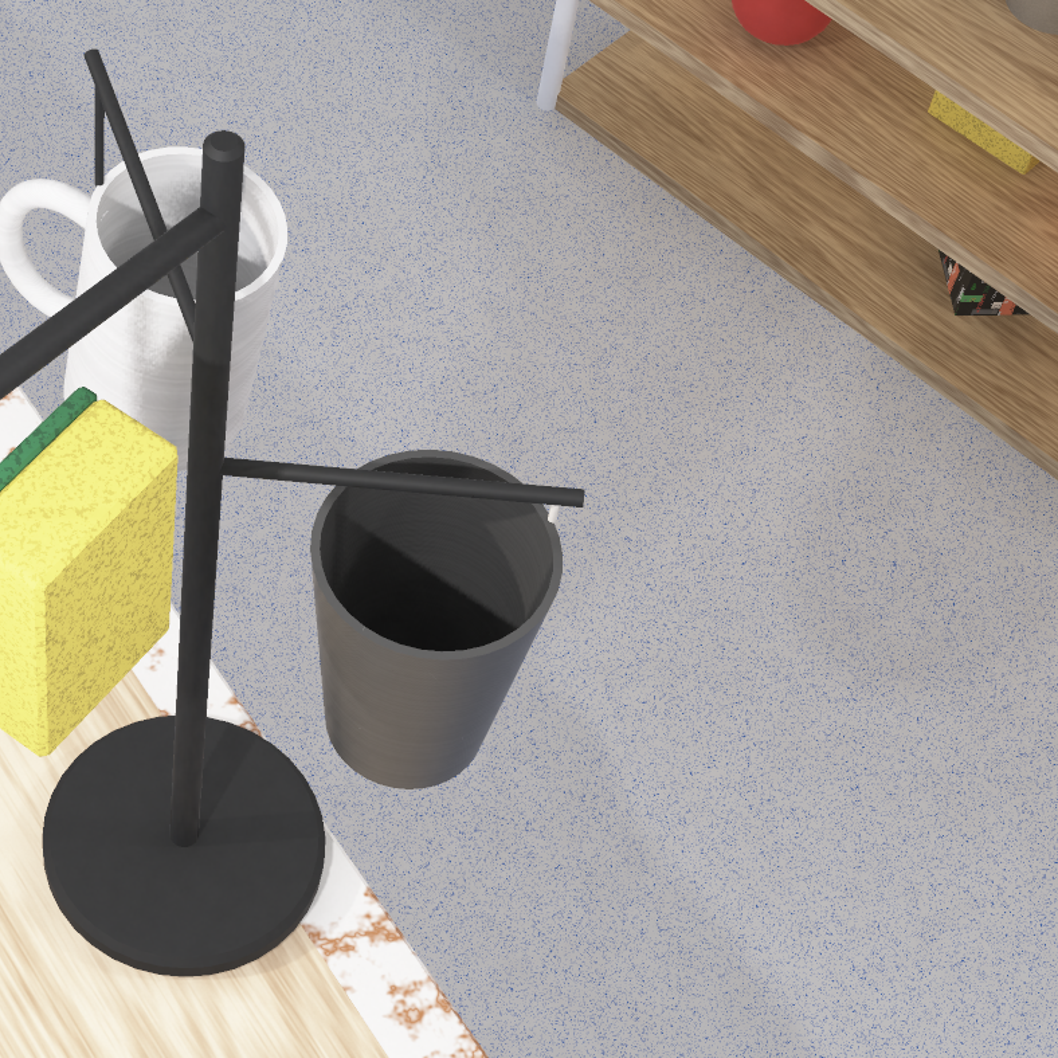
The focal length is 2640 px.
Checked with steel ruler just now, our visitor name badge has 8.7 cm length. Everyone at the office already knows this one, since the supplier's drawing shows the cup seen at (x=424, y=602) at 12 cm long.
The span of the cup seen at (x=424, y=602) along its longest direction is 12 cm.
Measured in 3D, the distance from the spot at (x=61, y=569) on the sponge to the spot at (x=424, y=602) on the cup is 28 cm.
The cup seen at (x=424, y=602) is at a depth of 107 cm.
